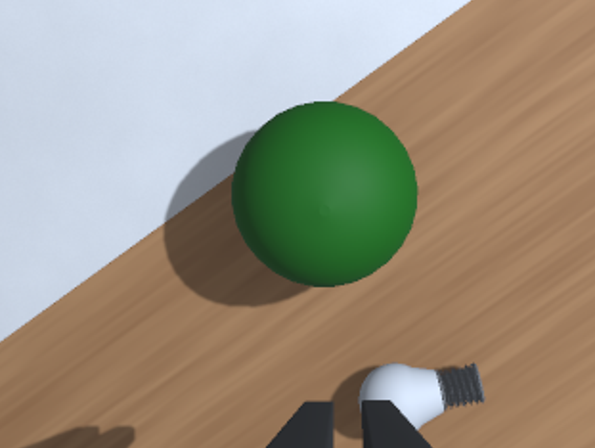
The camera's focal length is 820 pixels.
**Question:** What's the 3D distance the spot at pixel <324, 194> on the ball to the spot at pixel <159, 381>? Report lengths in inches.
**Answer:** around 4.4 inches

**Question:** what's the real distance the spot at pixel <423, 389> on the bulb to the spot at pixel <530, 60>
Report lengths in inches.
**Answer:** around 4.5 inches

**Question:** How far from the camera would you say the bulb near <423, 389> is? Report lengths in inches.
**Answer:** around 10.7 inches

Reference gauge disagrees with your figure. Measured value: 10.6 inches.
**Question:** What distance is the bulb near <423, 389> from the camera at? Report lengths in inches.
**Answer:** 10.6 inches

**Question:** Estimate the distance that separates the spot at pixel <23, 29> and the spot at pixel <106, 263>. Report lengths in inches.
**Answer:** around 3.2 inches

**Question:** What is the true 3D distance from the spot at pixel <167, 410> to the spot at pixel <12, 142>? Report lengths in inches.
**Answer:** around 4.2 inches

